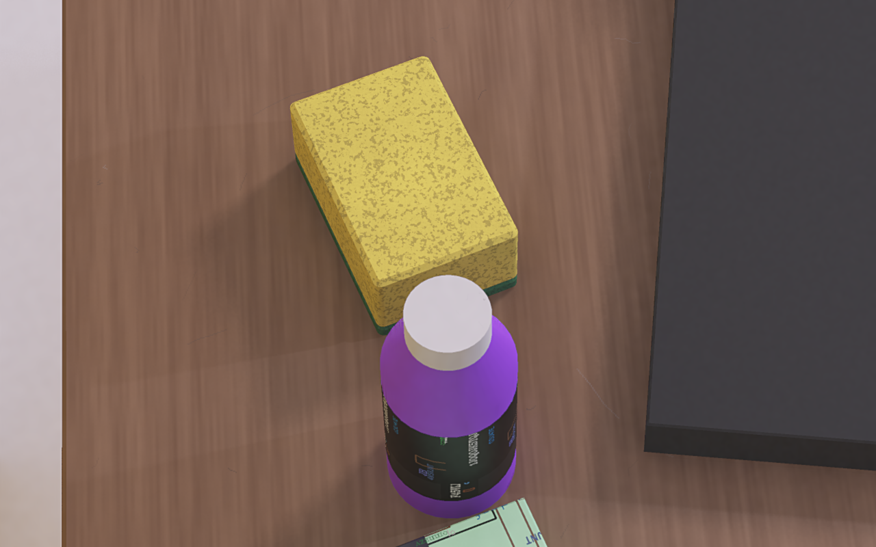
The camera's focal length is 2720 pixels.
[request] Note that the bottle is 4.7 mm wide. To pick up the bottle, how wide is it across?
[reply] 4.7 mm can't be right. It looks like about 4.7 centimeters.
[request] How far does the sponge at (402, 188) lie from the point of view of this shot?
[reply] I'd say 102.9 centimeters.
